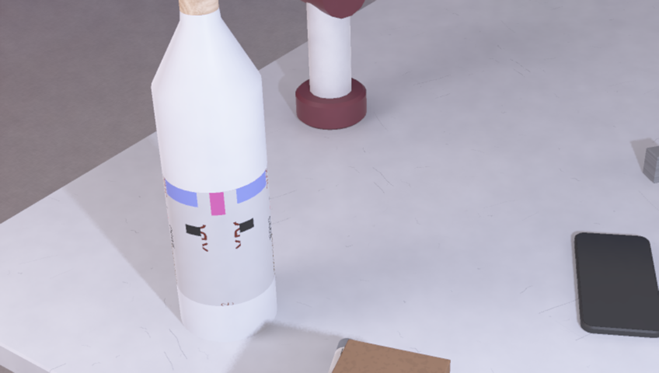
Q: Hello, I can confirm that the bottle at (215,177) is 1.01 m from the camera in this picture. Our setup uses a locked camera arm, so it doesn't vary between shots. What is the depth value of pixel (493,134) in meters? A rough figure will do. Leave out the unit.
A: 1.48
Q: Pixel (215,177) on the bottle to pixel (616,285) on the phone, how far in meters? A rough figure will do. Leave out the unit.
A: 0.47
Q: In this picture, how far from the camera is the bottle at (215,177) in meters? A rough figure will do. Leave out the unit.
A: 1.01
